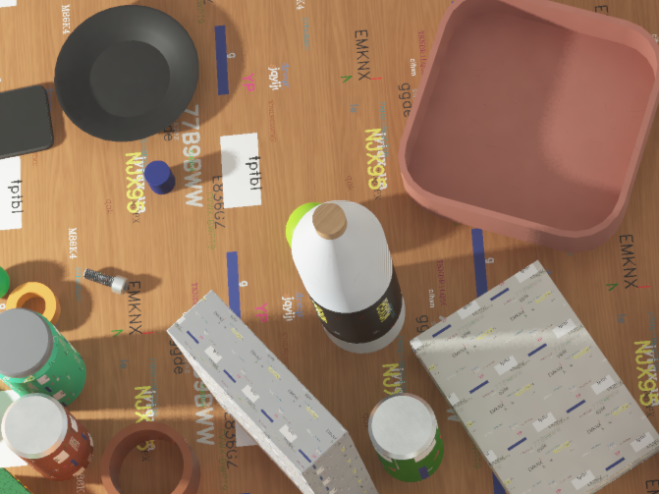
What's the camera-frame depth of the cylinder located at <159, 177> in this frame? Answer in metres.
Close to 2.2 m.
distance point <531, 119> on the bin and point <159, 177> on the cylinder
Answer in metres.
It comes to 0.4 m.
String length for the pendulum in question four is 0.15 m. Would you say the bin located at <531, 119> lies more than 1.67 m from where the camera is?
yes
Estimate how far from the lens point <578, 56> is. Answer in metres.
Close to 2.22 m.
